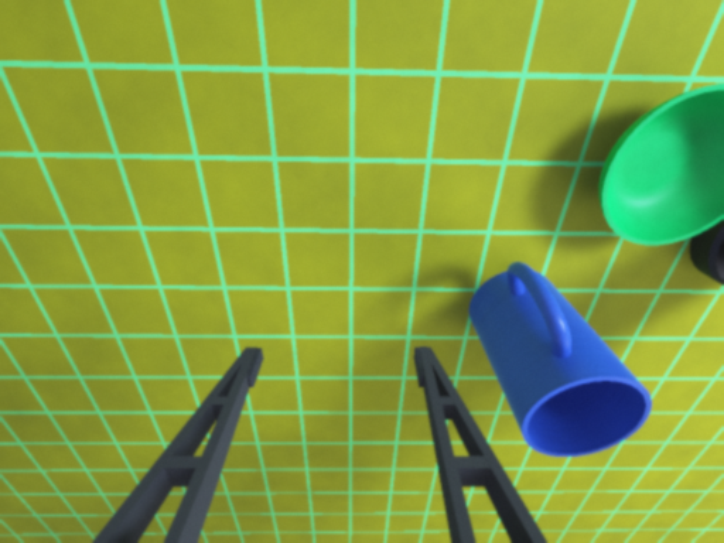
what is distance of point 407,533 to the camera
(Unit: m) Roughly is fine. 0.5
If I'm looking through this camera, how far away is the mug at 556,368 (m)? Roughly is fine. 0.2
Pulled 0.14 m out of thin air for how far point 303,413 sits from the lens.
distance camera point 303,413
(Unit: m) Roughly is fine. 0.36
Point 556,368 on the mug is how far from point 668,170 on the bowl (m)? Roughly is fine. 0.16
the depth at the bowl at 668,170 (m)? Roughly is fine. 0.24
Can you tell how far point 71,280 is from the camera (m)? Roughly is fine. 0.28
